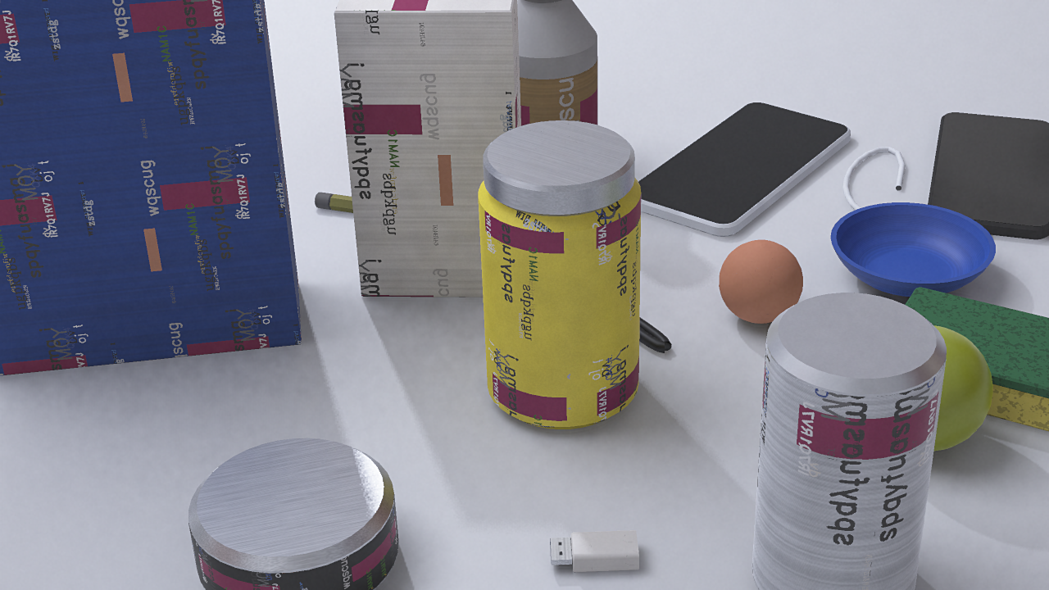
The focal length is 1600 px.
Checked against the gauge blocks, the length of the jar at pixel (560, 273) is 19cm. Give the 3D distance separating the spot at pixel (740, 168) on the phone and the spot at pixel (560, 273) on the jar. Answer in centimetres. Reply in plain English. The segment joining the spot at pixel (740, 168) on the phone and the spot at pixel (560, 273) on the jar has a length of 38cm.
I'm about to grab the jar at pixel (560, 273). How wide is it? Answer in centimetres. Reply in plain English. The width of the jar at pixel (560, 273) is 9.5cm.
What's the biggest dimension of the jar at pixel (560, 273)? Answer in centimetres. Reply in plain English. The longest visible dimension of the jar at pixel (560, 273) is 19cm.
